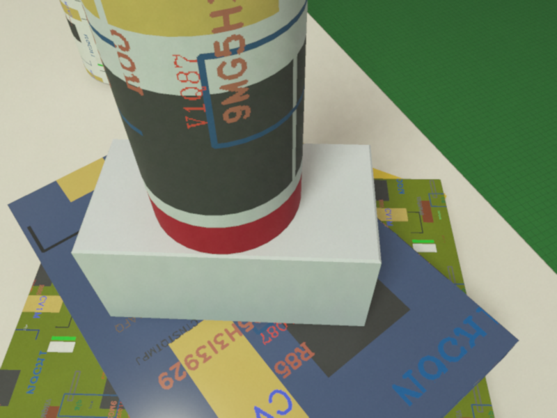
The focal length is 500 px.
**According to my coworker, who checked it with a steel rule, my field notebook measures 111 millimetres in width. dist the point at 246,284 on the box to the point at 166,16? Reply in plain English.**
The vector from the point at 246,284 on the box to the point at 166,16 has a length of 102 millimetres.

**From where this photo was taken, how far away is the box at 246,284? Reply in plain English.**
The camera sees the box at 246,284 at a depth of 175 millimetres.

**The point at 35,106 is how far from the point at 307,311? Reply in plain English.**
The direct distance between the point at 307,311 and the point at 35,106 works out to 266 millimetres.

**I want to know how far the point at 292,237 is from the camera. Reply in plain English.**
The camera is separated from the point at 292,237 by 166 millimetres.

